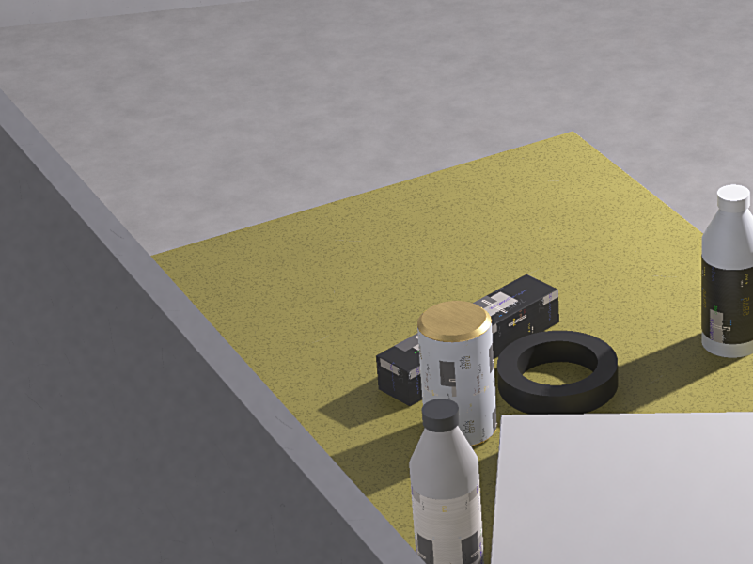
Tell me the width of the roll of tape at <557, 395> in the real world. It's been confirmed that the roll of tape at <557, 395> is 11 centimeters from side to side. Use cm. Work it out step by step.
Real size ≈ 11.0 cm (given)
So the width is 11.0 cm.
